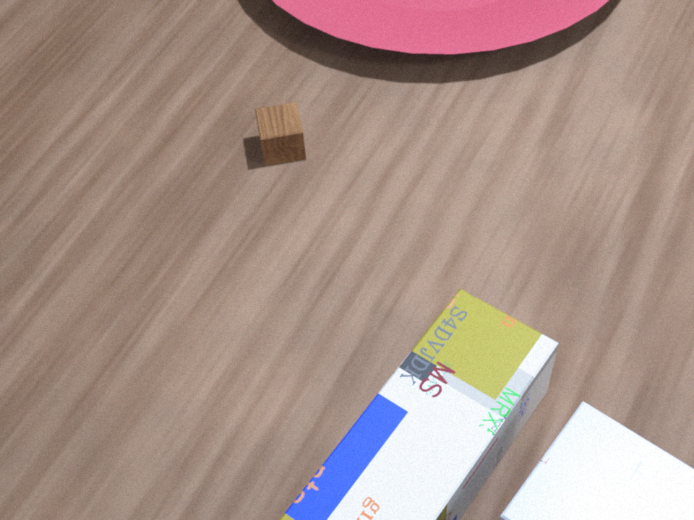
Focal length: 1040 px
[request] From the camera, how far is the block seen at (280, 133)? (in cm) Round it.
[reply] 48 cm
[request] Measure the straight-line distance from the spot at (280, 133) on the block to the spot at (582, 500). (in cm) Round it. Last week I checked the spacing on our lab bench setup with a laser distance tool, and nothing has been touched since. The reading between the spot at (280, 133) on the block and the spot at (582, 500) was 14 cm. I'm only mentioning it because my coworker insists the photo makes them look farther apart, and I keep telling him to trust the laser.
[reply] 14 cm
